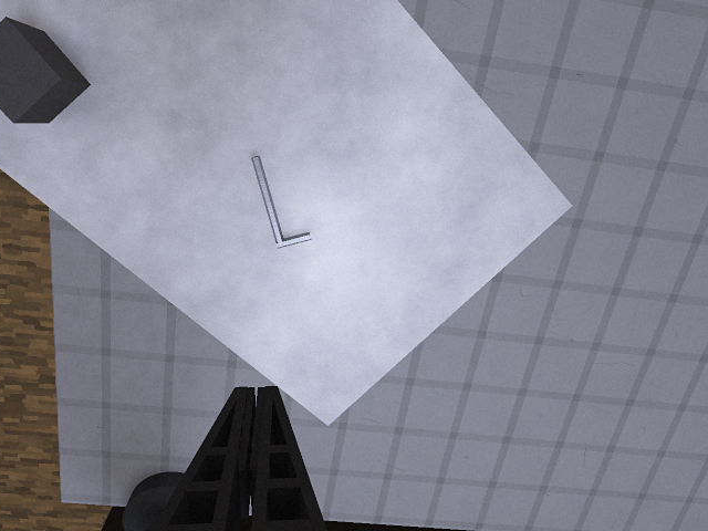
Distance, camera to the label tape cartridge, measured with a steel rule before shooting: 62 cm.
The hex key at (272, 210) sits 35 cm from the camera.
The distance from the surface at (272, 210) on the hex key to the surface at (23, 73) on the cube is 19 cm.
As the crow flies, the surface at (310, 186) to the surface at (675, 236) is 32 cm.
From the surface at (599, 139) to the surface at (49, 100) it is 41 cm.
